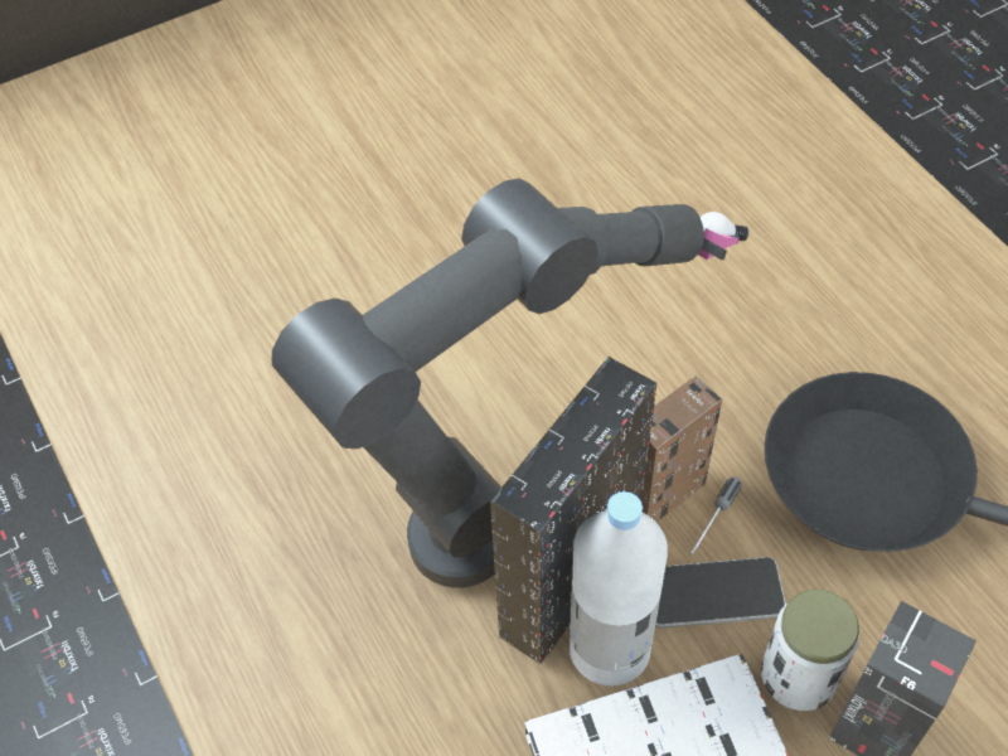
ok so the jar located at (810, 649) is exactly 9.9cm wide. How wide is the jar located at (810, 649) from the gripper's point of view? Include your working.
Real size ≈ 9.9 cm (as stated)
So the width is 9.9 cm.
